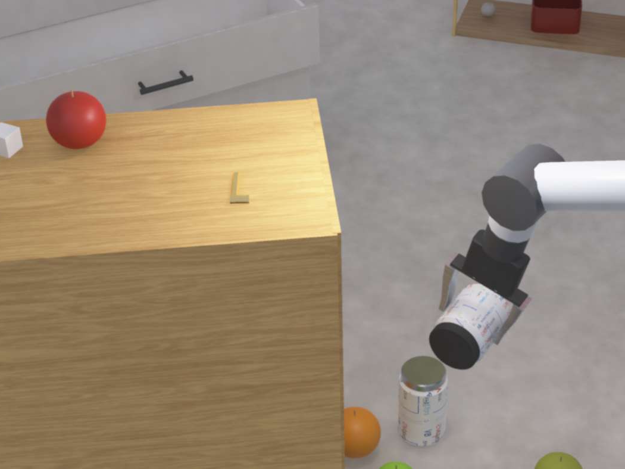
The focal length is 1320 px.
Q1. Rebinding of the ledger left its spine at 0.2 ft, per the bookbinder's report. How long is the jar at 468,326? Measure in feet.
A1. About 0.4 ft

